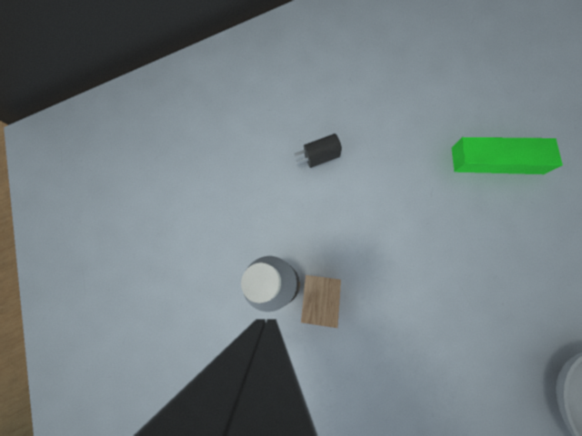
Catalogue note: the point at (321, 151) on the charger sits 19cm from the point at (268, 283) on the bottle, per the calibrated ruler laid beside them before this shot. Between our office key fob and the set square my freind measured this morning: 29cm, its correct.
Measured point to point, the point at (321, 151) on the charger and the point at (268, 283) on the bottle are 19cm apart.
